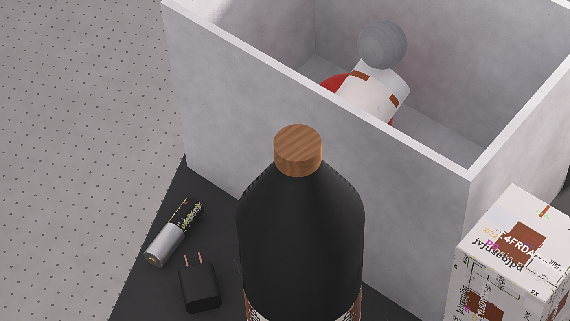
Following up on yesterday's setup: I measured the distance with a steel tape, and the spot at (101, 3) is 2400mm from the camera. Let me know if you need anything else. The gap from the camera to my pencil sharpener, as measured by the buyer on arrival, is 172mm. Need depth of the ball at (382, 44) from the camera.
about 910mm
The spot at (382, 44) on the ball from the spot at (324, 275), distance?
about 263mm
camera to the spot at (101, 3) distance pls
2400mm
